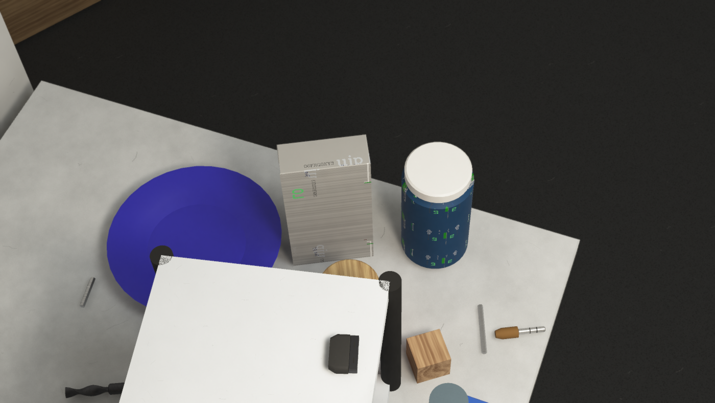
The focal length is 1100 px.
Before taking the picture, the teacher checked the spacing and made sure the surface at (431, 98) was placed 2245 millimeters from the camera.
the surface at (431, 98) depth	2245 millimeters
